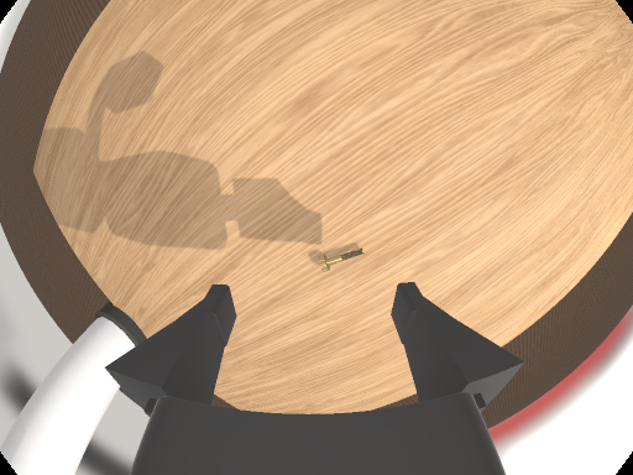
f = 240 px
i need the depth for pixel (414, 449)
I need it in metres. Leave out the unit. 0.027
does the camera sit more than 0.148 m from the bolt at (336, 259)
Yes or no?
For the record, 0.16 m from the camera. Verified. Yes.
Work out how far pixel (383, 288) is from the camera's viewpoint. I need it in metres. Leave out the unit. 0.177
